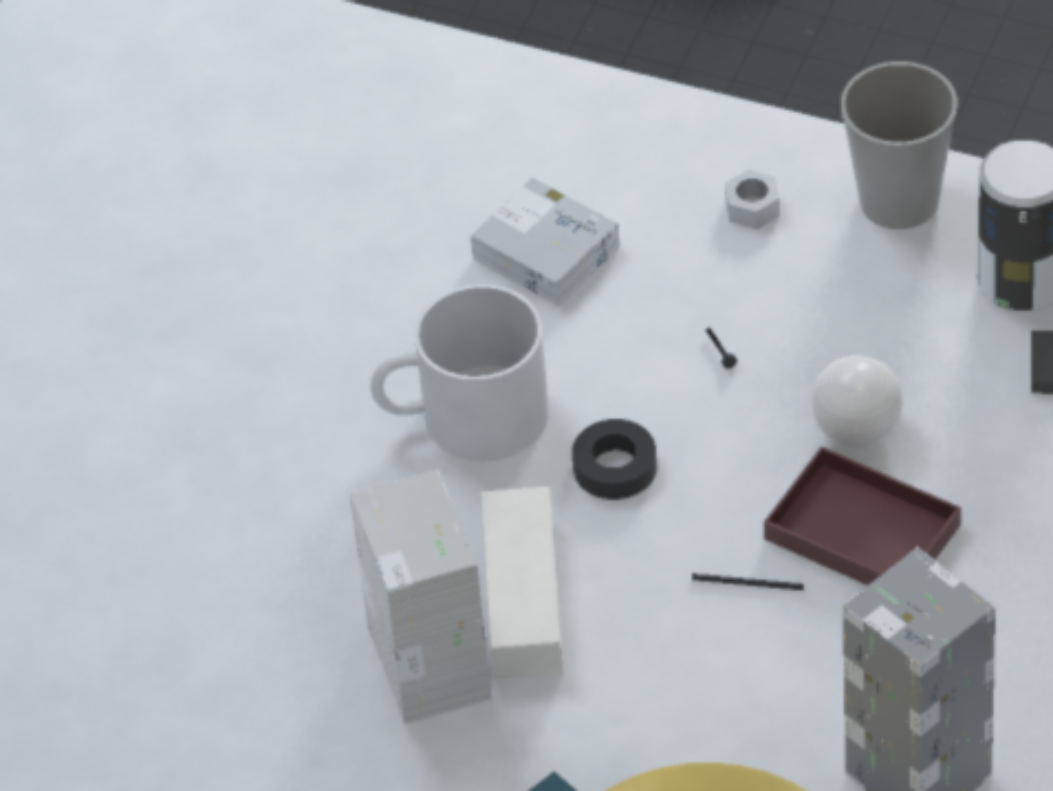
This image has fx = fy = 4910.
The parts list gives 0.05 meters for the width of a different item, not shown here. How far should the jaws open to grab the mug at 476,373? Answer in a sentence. For the mug at 476,373, the width is 0.12 meters.
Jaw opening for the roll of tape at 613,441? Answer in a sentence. The true width of the roll of tape at 613,441 is 0.06 meters.
